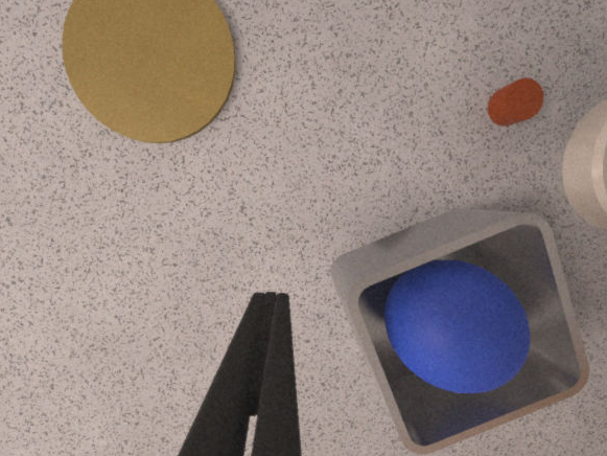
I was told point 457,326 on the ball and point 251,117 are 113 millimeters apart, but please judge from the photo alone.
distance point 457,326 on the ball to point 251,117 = 154 millimeters.
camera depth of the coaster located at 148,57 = 152 millimeters.
